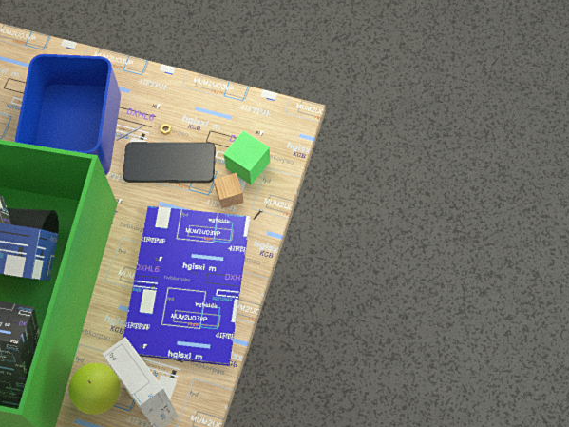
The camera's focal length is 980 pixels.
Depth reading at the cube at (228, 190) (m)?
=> 1.53
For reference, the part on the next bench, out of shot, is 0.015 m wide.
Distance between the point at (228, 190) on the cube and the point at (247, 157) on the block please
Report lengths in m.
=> 0.06
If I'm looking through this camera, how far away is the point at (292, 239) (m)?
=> 2.22
